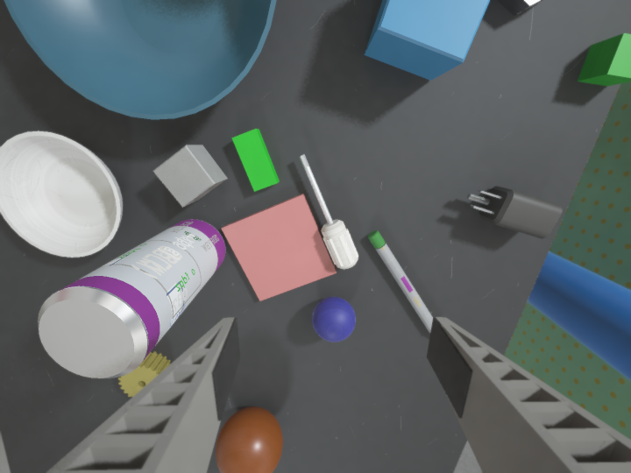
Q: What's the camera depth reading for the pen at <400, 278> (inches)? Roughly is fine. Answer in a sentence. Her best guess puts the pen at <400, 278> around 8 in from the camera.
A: It's roughly 10 in from the lens.
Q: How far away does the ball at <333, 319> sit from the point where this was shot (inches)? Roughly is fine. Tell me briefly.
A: Roughly 10 in.
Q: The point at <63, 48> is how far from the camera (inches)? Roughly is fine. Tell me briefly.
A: Close to 8 in.
